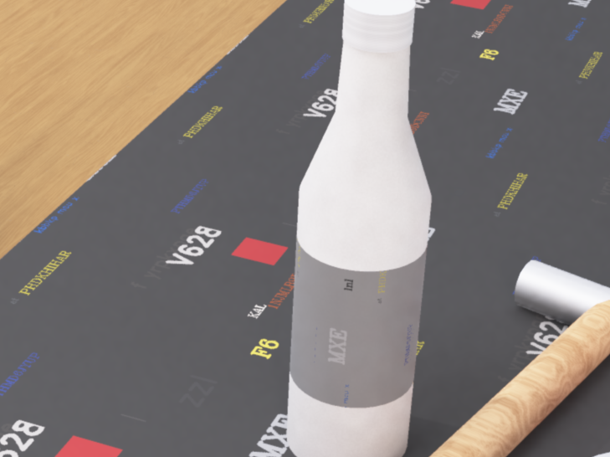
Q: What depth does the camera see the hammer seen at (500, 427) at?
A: roughly 80.8 cm
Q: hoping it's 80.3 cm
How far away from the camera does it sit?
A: roughly 80.8 cm
